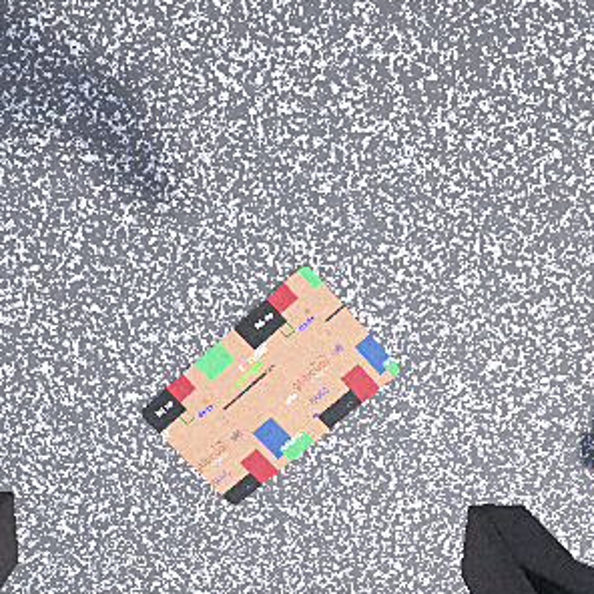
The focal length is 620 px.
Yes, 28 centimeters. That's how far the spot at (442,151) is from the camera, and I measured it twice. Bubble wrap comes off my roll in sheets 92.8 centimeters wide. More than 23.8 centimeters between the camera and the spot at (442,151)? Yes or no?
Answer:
yes
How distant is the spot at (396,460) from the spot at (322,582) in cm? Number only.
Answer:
8
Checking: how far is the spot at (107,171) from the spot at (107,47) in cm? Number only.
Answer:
5.1
